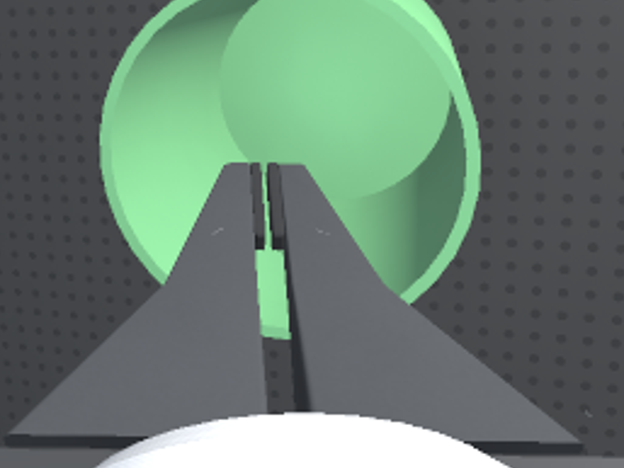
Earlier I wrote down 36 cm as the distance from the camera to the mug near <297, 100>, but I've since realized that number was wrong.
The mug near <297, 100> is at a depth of 29 cm.
